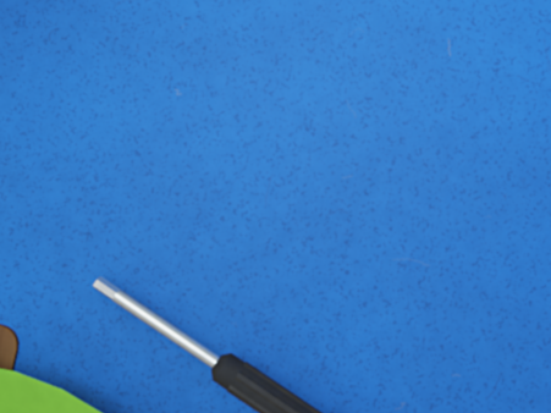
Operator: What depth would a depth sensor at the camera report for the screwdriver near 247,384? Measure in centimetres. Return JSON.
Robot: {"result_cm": 27}
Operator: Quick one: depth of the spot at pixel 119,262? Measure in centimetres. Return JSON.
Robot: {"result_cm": 29.1}
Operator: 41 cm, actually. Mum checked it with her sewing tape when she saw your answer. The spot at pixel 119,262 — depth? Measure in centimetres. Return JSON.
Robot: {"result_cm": 41}
